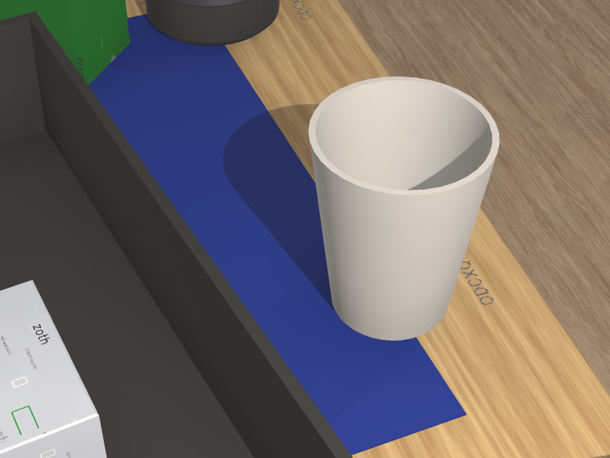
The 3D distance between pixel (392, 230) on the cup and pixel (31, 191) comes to 22 cm.
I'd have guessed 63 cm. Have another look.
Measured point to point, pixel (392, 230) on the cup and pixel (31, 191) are 22 cm apart.
